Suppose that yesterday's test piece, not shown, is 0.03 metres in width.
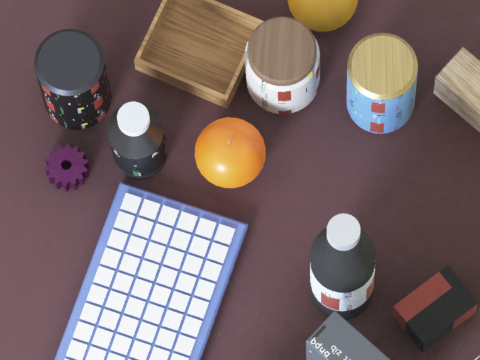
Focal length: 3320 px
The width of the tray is 0.1 metres.
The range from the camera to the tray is 3.24 metres.
